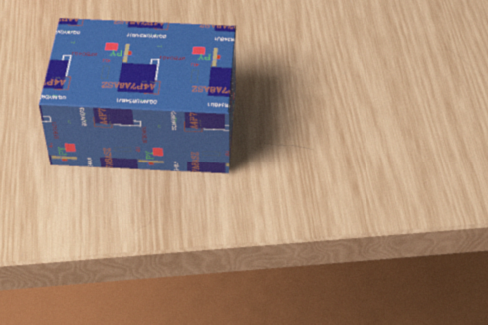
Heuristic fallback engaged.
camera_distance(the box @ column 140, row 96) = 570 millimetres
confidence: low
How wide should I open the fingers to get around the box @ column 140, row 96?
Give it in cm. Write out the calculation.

Distance: about 68.7 cm
Edge pixels: (41, 90), (234, 99)
Size in pixels = sqrt((234 - 41)^2 + (99 - 90)^2) = 193 px
Focal length: about 1120 px
Physical size = distance * size in pixels / focal length = 68.7 * 193 / 1120 = 11.8 cm
